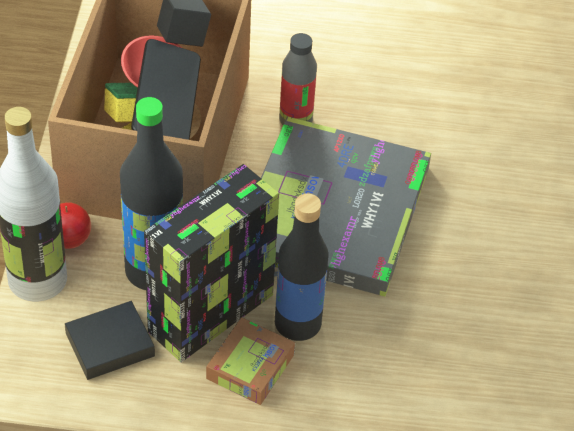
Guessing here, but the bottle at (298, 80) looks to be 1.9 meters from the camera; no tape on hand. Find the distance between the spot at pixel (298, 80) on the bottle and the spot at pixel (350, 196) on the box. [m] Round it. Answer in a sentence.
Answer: A straight line from the spot at pixel (298, 80) on the bottle to the spot at pixel (350, 196) on the box would be 0.2 meters long.
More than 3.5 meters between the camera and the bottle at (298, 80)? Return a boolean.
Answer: false
